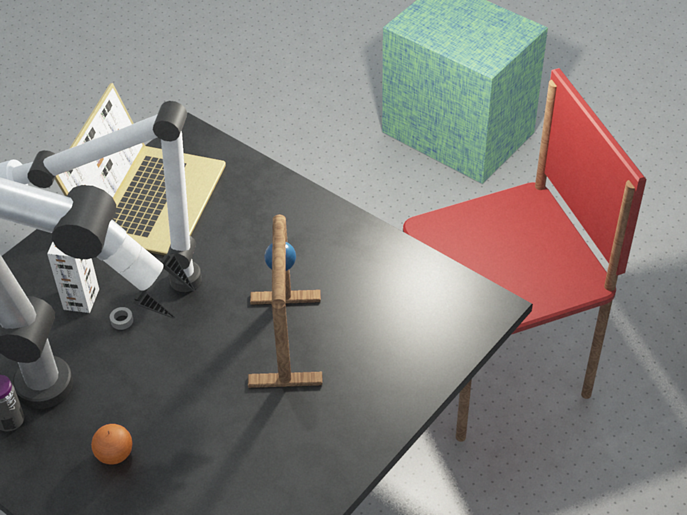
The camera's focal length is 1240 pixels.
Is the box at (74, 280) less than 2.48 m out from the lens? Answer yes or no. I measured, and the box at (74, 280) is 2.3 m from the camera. Yes.
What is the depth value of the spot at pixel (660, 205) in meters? 3.27
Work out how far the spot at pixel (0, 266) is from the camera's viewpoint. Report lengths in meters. 2
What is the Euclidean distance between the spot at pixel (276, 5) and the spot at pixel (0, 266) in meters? 2.07
